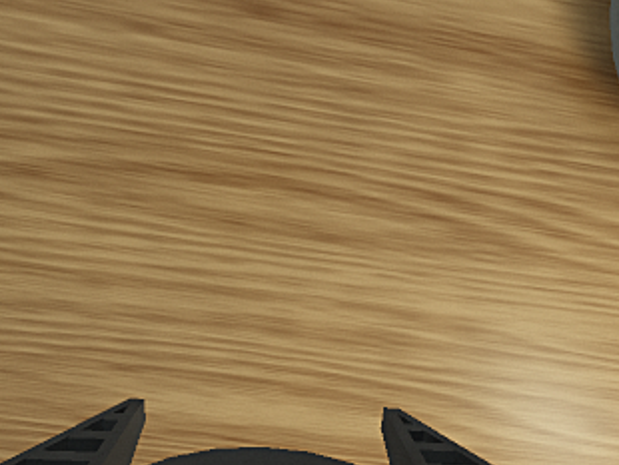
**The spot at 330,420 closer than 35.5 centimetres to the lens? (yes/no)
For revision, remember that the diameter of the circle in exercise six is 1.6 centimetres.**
yes

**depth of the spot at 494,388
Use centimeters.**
approx. 29.5 centimetres

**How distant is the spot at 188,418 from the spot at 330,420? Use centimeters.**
approx. 8.7 centimetres

